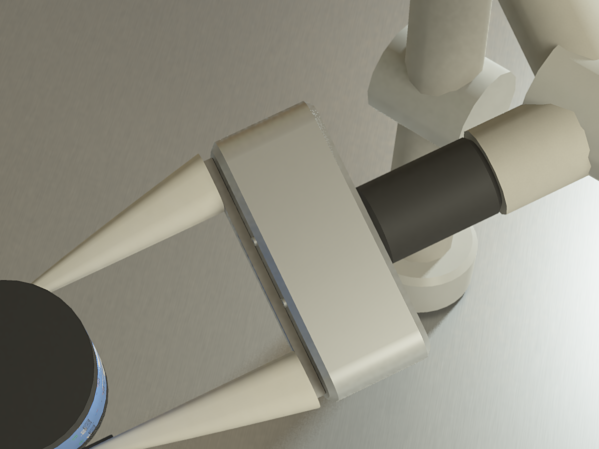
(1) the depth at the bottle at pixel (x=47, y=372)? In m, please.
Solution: 0.884
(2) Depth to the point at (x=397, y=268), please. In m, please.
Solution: 1.358
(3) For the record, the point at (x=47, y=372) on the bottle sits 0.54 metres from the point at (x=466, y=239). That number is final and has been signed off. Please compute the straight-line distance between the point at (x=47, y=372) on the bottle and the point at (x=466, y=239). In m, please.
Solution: 0.54
